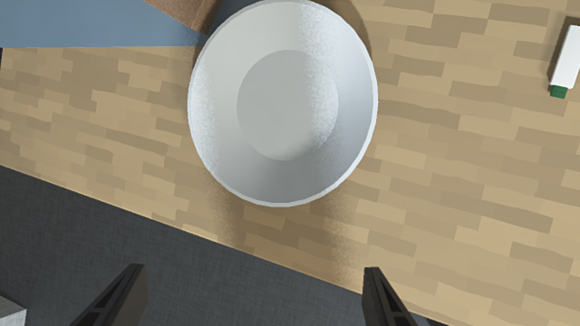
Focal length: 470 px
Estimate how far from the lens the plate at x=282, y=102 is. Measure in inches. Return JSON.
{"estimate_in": 13.9}
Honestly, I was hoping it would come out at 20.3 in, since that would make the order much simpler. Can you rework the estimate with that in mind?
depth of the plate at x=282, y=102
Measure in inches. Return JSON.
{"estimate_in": 13.9}
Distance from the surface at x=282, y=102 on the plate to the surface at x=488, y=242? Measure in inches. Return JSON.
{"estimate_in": 6.8}
